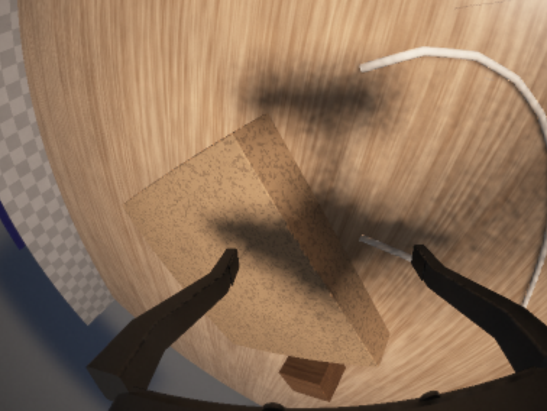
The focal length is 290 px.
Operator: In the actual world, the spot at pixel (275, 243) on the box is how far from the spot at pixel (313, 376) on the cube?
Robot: 0.191 m.
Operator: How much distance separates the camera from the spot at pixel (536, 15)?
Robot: 0.072 m.
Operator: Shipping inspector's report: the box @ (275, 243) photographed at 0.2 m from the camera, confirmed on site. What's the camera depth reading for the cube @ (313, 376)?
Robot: 0.3 m.
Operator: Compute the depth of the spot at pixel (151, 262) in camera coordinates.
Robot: 0.482 m.
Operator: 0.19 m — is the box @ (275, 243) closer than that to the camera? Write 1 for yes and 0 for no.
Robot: 0
